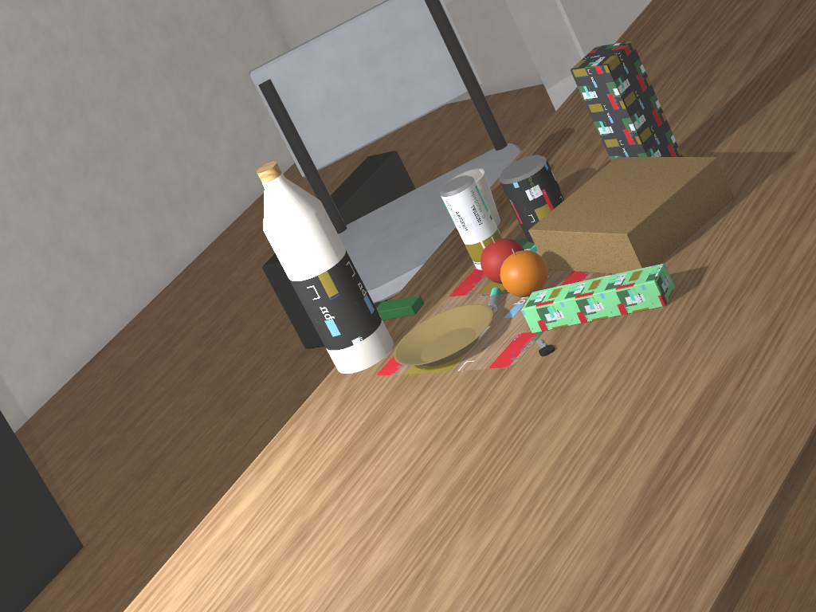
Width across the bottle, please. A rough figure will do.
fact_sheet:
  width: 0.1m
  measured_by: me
0.1m

